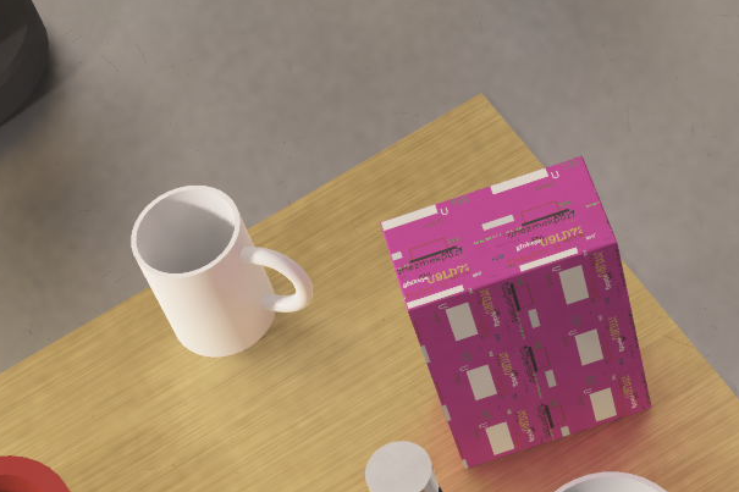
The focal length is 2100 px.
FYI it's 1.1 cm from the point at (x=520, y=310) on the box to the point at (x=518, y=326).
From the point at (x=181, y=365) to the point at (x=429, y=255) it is 20.5 cm.
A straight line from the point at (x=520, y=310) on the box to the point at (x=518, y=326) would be 1.1 cm long.
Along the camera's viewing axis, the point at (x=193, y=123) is 111.7 cm out.
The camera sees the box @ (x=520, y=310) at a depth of 87.3 cm.
